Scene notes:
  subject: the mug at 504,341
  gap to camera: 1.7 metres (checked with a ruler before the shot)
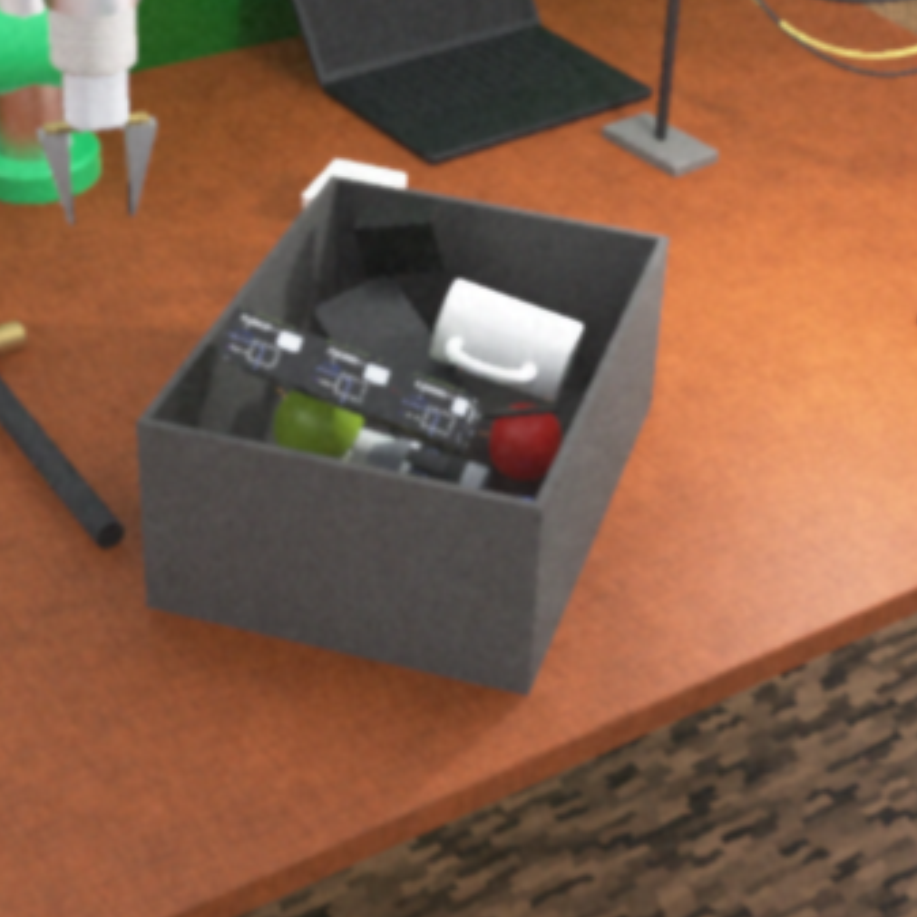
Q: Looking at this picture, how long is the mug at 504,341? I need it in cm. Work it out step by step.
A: Depth = 170.0 cm (your figure)
Edge pixels: (442, 318), (570, 364)
Apparent size = √((570 - 442)² + (364 - 318)²) = 136 px
Focal length ≈ 2120 px
Actual size = depth · apparent size / focal length = 170.0 · 136 / 2120 = 10.9 cm
